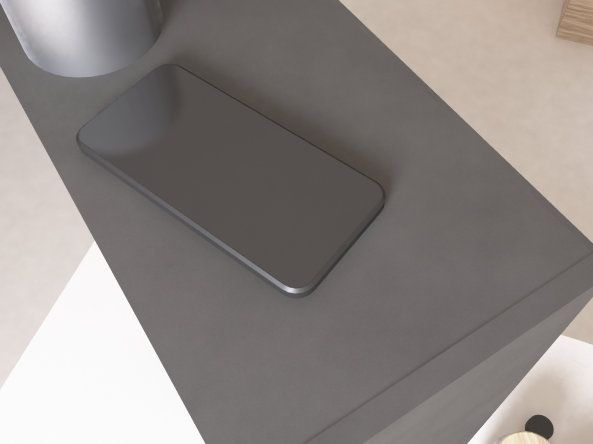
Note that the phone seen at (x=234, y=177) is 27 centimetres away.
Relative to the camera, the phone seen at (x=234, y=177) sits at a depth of 27 centimetres.
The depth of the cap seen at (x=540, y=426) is 77 centimetres.
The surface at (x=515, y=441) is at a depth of 66 centimetres.
